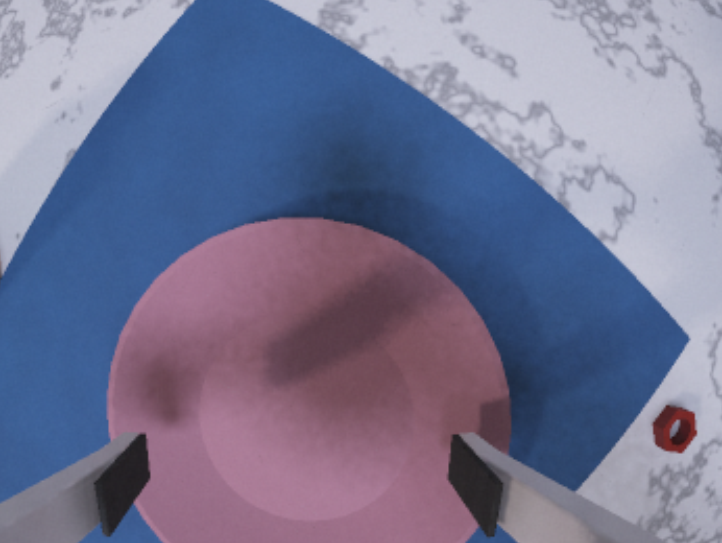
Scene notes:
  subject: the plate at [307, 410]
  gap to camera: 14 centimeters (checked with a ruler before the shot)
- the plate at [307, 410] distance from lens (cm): 14
